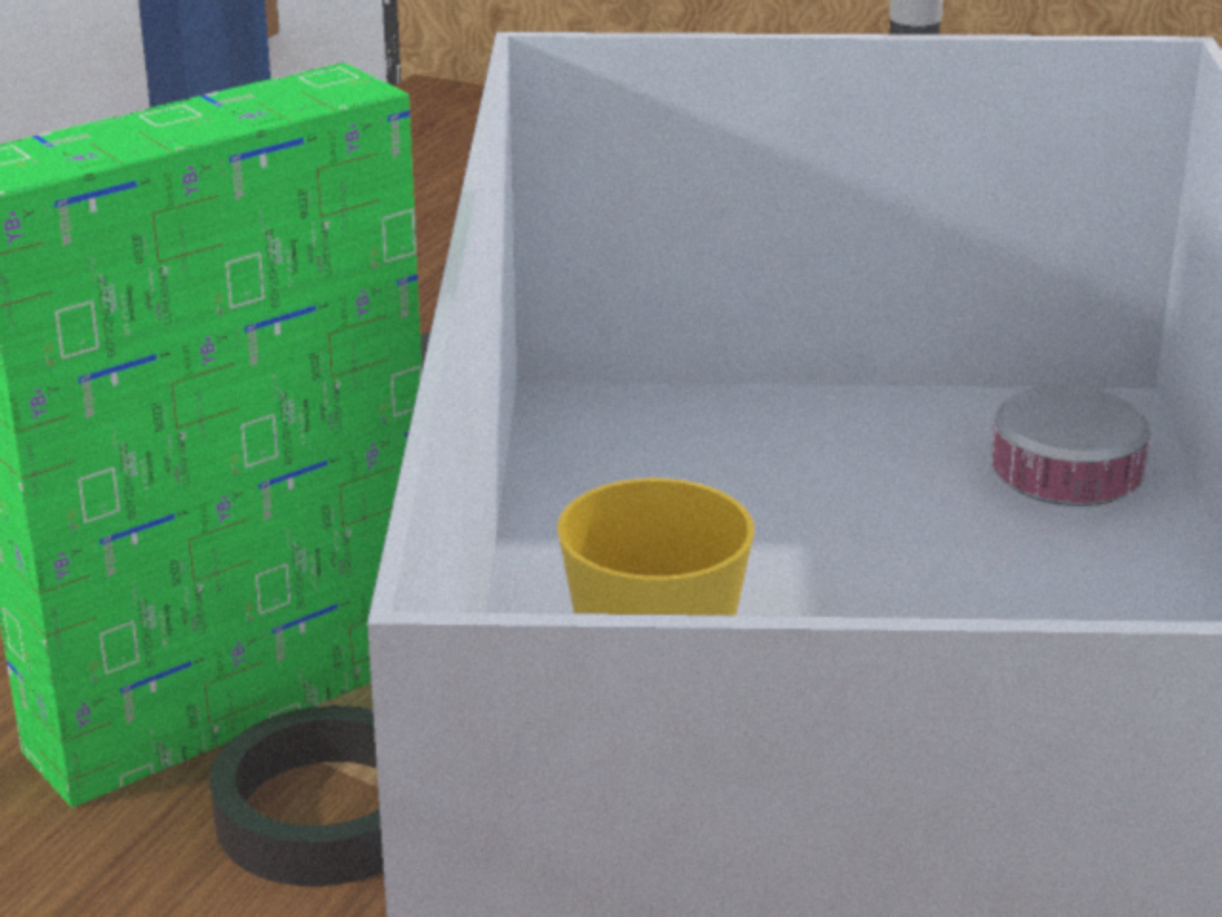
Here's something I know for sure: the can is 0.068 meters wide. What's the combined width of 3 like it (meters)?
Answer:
Going by the figure you gave, it's 0.204 meters.
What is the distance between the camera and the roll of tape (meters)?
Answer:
It's 0.753 meters away.
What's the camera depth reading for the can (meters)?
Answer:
The depth is 0.973 meters.
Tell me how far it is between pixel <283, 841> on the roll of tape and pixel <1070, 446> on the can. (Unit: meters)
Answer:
0.408 meters
